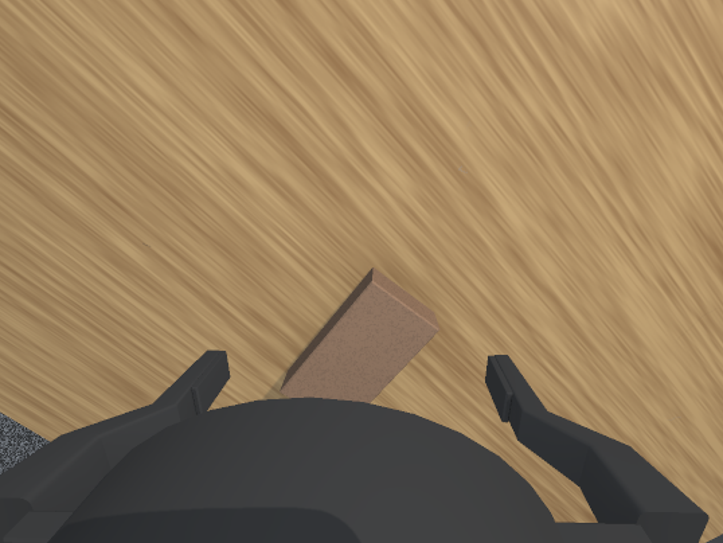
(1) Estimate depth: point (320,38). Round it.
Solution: 16cm
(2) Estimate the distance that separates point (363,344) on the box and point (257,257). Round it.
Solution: 7cm
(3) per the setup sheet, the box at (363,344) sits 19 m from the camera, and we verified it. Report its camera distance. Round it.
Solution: It looks closer to 19cm, so I'd double-check that 19 m.
